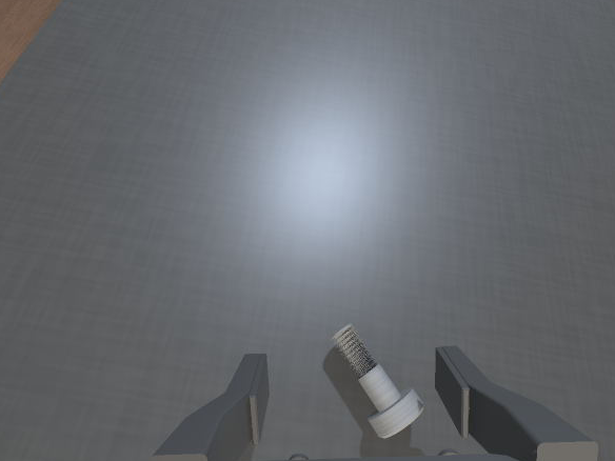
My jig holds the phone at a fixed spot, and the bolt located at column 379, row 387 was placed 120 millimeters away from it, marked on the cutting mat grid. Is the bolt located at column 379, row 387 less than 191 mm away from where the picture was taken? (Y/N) Y
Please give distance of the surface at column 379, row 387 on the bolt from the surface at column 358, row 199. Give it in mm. 77 mm
